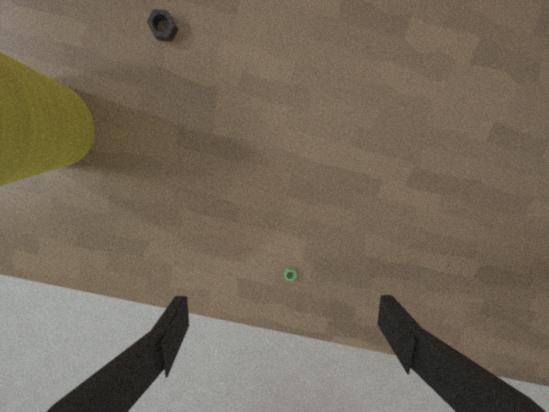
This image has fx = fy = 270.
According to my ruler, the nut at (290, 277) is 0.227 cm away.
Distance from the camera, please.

It looks closer to 0.227 m, so I'd double-check that 0.227 cm.

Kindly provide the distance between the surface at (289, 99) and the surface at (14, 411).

About 1.736 m.

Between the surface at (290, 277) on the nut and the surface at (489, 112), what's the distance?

About 0.203 m.

